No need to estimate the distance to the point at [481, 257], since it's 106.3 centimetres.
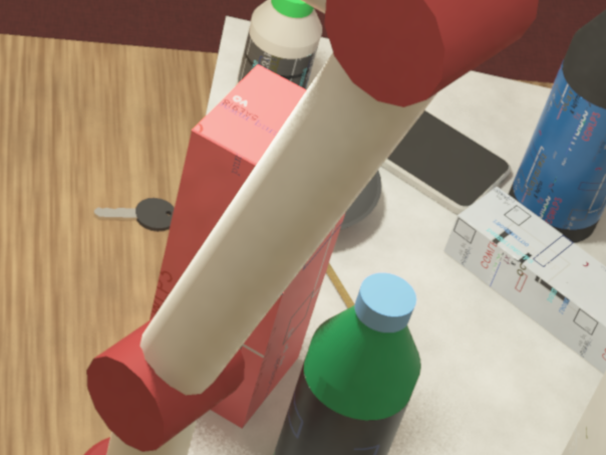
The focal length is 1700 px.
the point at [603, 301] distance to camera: 103.3 centimetres
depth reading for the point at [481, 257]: 106.3 centimetres
